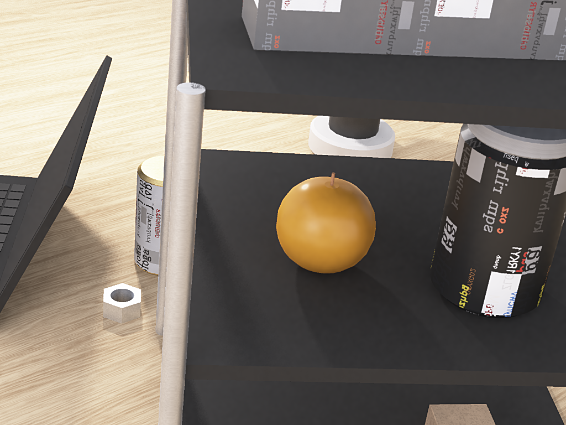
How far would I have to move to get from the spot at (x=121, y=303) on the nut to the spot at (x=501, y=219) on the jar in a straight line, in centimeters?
It's about 47.6 cm.

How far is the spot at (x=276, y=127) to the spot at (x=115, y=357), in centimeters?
57.6 cm or so.

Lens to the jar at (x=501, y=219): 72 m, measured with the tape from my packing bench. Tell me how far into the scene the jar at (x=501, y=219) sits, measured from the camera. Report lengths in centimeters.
That 72 m doesn't fit this picture. I'd estimate 72.3 cm.

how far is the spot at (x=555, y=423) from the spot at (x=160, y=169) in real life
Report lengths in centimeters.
Roughly 48.3 cm.

